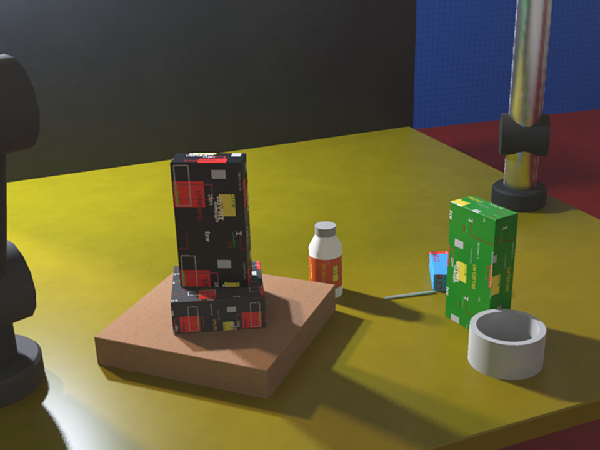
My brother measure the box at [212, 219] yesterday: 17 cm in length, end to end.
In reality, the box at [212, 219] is 9 cm wide.
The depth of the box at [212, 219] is 103 cm.
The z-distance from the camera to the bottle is 118 cm.
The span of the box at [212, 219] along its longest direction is 17 cm.
